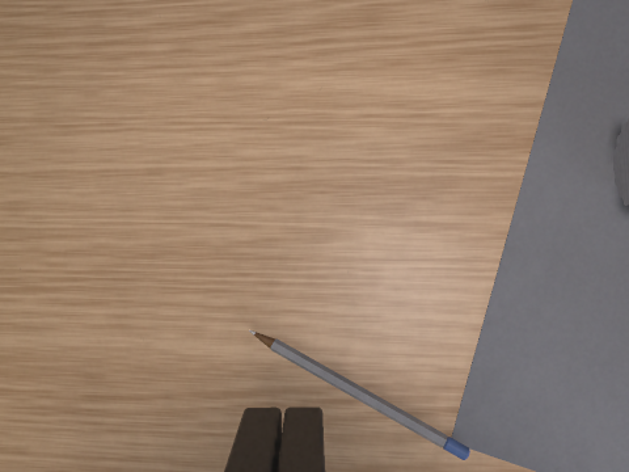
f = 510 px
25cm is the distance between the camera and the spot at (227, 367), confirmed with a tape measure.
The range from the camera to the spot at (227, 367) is 25cm.
